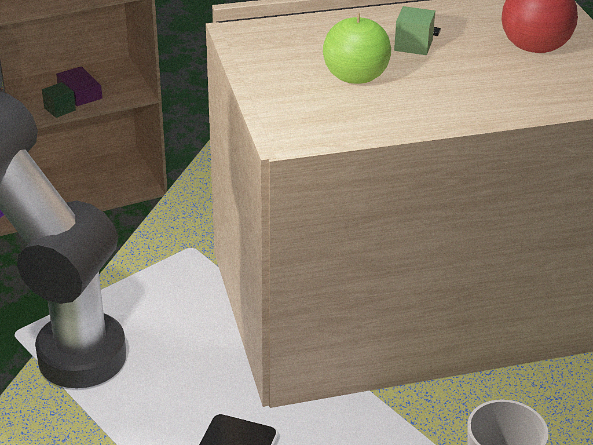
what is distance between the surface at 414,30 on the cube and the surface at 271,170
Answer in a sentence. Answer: Between the surface at 414,30 on the cube and the surface at 271,170, the distance is 10.2 inches.
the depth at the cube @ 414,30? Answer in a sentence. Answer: The cube @ 414,30 has a depth from the camera of 49.4 inches.
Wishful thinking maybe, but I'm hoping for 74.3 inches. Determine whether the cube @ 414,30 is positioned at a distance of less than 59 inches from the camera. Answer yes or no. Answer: yes
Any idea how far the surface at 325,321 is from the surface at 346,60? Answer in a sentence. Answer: Taking depth into account, the surface at 325,321 and the surface at 346,60 are 10.7 inches apart.
